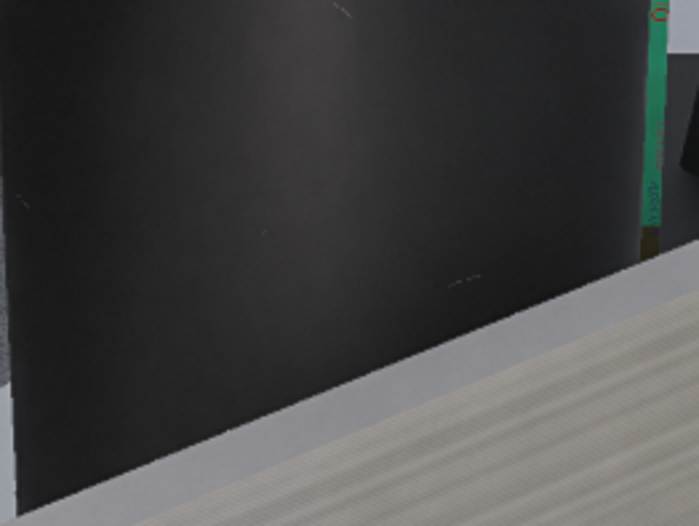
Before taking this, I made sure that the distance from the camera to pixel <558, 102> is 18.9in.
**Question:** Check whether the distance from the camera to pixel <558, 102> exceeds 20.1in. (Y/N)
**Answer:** N

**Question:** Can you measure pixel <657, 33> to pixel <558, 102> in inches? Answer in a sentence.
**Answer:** It comes to 3.1in.

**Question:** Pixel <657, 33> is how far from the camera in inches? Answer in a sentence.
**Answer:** That's 21.9in.

